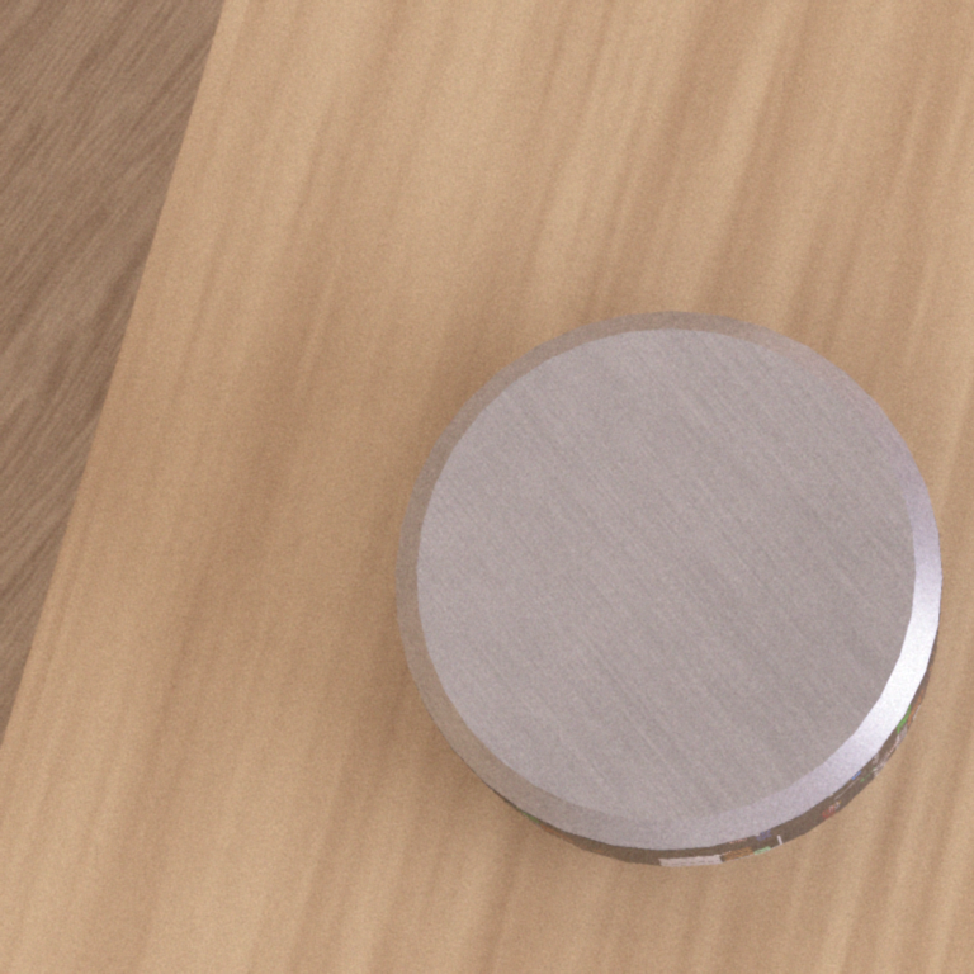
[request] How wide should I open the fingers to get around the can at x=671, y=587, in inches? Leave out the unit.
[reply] 3.4
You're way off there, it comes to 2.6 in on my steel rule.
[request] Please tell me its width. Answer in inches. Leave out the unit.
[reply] 2.6
